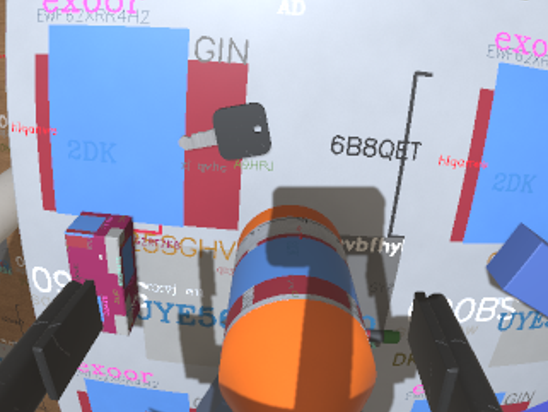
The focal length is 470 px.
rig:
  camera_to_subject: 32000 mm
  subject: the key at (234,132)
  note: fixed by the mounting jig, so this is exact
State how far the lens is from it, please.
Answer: About 227 mm, going by the photo. Is 32000 mm a typo?
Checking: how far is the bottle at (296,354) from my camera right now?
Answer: 147 mm
